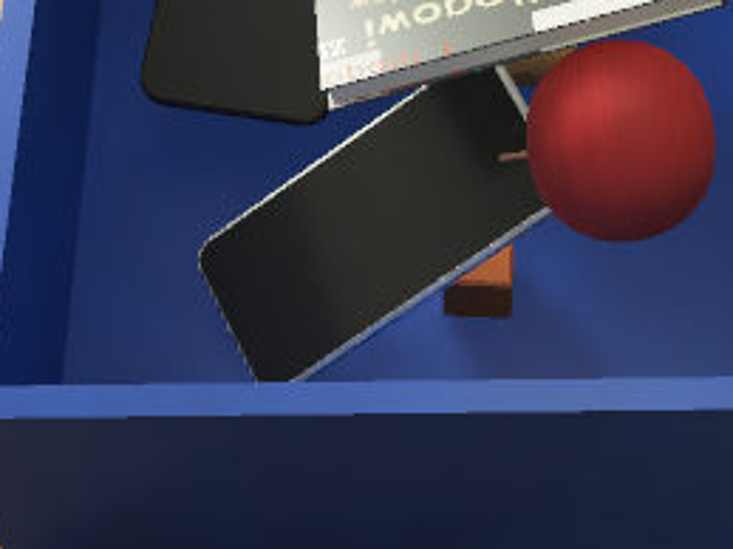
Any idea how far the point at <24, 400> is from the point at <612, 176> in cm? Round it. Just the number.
20
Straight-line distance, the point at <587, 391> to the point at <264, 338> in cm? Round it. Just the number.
17
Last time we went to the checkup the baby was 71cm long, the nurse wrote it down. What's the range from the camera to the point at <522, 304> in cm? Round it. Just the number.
82
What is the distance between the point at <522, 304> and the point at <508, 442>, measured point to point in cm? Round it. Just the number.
14
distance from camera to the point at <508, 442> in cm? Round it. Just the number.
68
